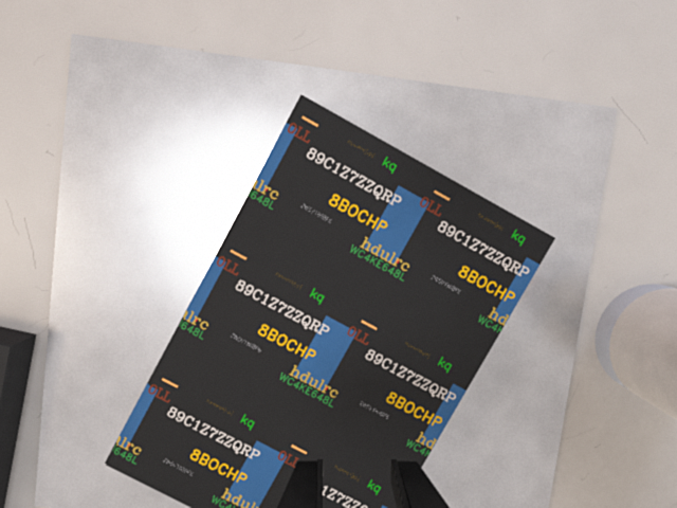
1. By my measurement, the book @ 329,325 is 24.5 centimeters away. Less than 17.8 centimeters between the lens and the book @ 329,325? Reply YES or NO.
NO
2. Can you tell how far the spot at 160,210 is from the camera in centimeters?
27.3 centimeters
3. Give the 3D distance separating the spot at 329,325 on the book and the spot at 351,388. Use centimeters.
3.1 centimeters
